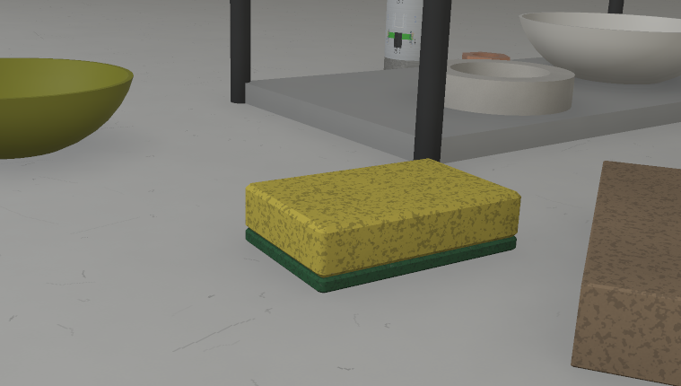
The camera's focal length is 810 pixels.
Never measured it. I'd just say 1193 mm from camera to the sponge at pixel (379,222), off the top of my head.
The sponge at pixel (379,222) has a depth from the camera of 320 mm.
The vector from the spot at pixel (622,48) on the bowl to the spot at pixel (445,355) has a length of 484 mm.
